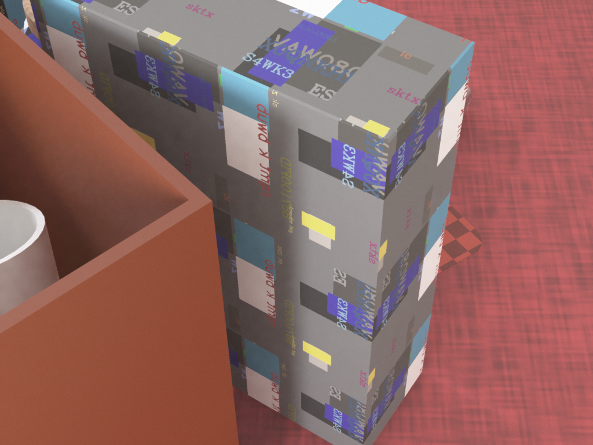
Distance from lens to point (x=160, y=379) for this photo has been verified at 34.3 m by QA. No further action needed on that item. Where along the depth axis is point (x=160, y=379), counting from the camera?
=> That 34.3 m doesn't fit this picture. I'd estimate 34.3 centimetres.
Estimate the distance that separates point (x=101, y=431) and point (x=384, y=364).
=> ~14.9 centimetres.
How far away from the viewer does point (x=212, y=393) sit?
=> ~37.6 centimetres.
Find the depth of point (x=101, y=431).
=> ~33.6 centimetres.
